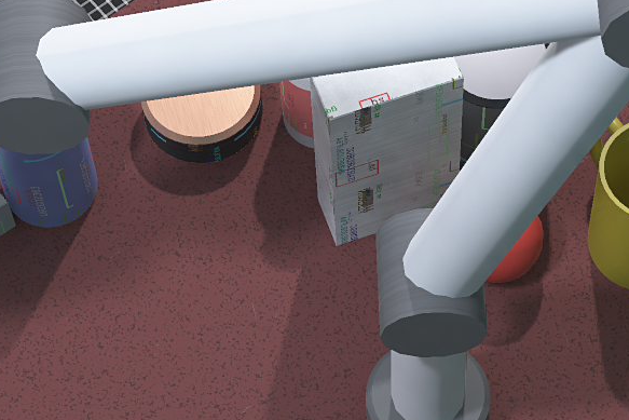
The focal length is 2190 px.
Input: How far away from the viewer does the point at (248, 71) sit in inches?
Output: 44 inches
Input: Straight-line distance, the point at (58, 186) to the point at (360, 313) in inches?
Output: 8.8 inches
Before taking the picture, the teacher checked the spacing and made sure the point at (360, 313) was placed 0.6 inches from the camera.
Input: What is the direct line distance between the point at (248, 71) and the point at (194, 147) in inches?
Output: 16.4 inches
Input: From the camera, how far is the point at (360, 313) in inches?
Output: I think there's been a mix-up: it looks like 58.9 inches, not 0.6 inches.
